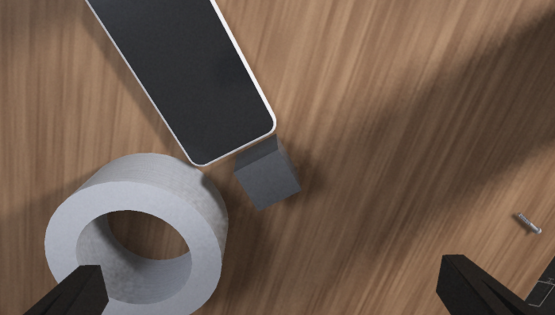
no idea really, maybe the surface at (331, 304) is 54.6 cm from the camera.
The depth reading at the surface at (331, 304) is 30.6 cm.
